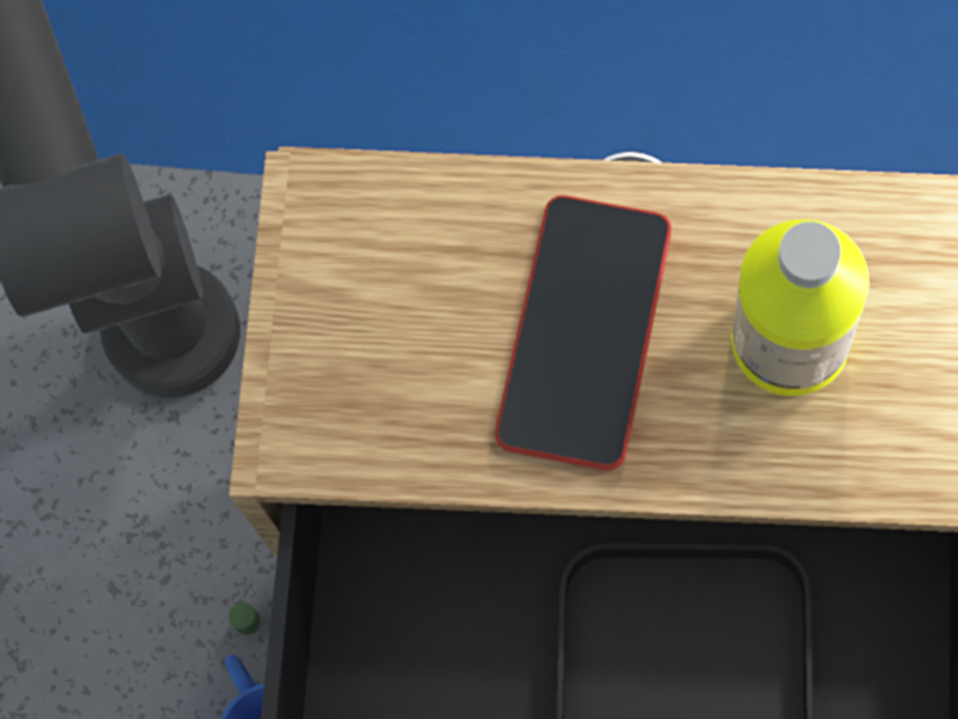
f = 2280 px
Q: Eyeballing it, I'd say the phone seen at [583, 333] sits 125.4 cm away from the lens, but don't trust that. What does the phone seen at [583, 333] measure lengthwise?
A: 14.8 cm.
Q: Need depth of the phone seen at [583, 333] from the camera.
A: 124.1 cm.
